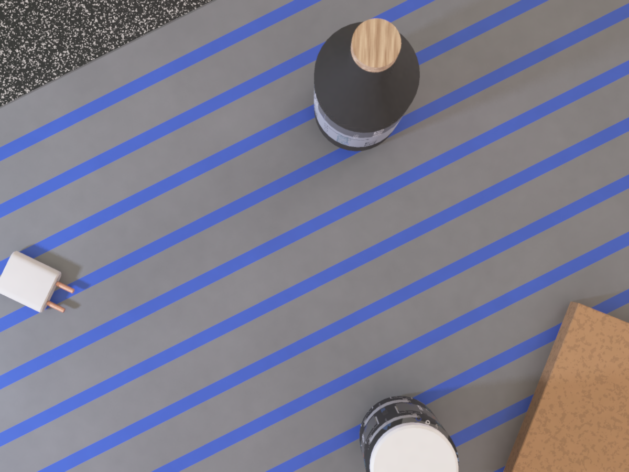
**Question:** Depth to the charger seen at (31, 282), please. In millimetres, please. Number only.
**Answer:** 923

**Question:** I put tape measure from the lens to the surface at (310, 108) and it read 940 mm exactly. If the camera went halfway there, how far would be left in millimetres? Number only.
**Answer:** 470

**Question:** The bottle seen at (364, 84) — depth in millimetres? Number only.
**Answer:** 701

